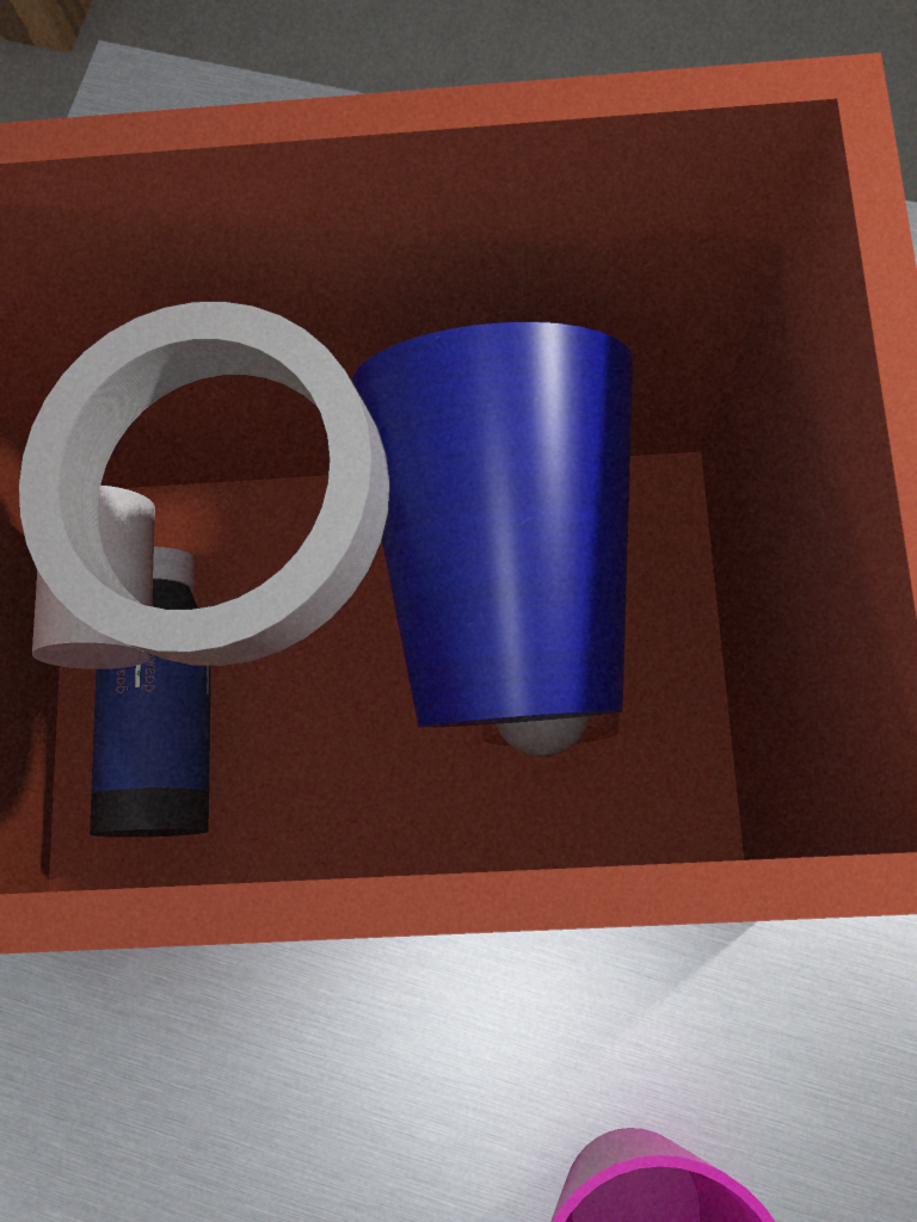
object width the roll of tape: 10 cm
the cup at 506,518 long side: 11 cm
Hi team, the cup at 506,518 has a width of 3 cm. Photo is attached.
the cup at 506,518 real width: 3 cm
